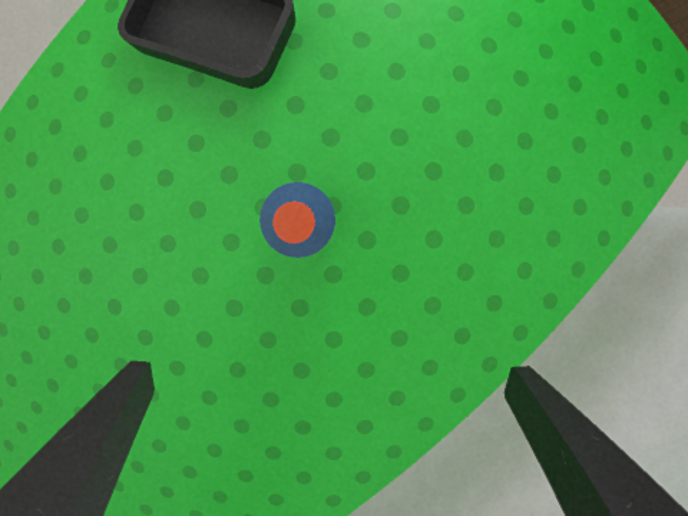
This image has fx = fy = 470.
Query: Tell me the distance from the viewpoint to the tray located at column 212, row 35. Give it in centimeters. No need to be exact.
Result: 43
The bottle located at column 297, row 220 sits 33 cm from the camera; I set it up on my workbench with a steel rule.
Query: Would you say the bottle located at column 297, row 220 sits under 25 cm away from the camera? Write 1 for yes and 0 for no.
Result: 0
